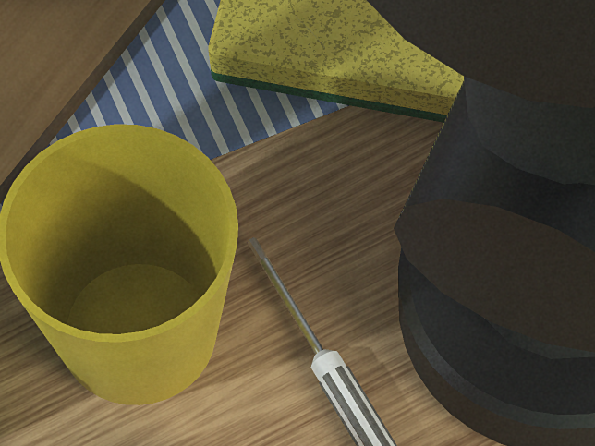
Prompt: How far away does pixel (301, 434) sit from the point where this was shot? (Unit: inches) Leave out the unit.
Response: 42.9

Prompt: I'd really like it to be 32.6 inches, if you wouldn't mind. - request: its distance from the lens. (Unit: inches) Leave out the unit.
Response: 42.9

